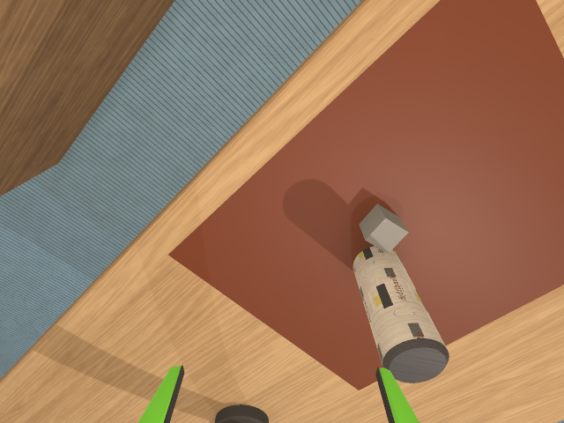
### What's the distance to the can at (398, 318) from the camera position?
265 mm from the camera.

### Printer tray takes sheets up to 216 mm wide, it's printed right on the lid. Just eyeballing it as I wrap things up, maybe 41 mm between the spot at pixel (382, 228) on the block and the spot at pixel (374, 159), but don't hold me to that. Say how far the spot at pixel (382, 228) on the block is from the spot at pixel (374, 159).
About 68 mm.

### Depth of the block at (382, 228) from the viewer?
Somewhere near 313 mm.

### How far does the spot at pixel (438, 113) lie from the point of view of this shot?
288 mm.

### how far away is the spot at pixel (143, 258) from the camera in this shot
370 mm.

